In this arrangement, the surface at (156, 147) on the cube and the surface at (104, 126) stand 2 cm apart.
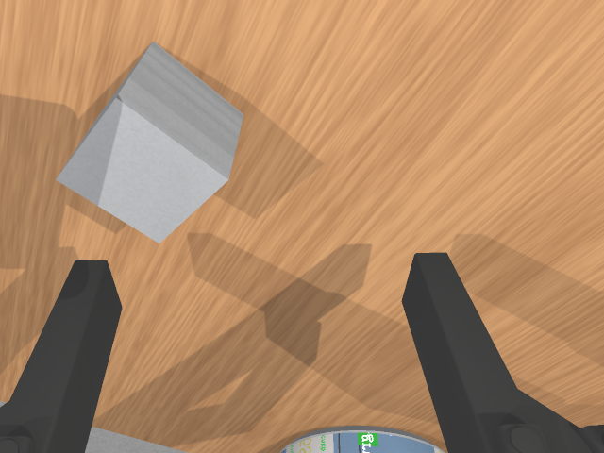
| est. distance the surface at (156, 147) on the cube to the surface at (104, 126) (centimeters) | 2 |
